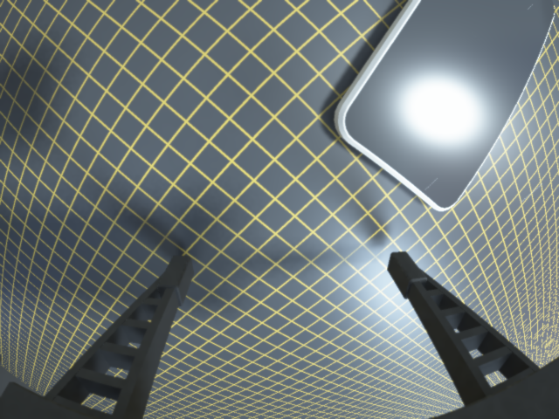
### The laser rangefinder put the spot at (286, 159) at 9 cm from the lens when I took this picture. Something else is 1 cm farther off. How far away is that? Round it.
10 cm

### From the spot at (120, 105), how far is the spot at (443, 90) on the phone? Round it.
11 cm

